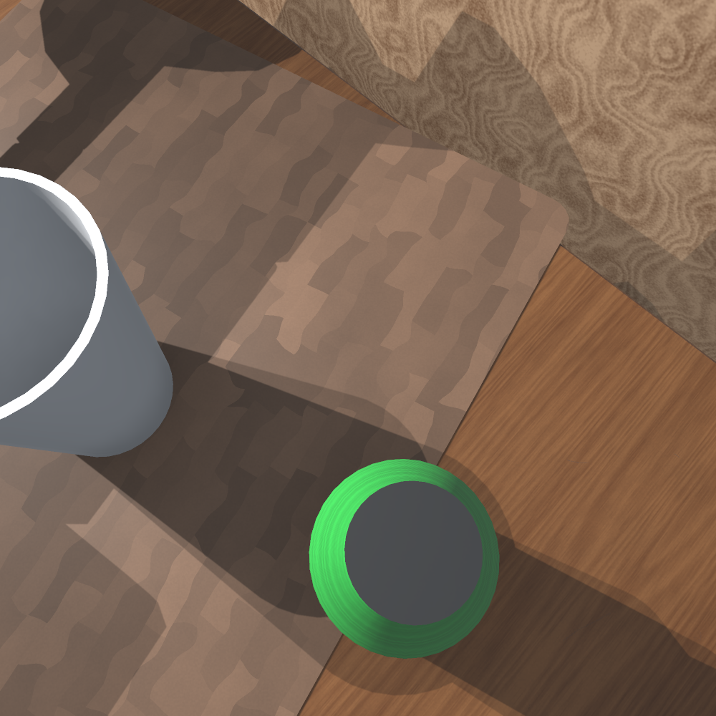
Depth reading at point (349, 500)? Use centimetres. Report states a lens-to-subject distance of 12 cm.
12 cm

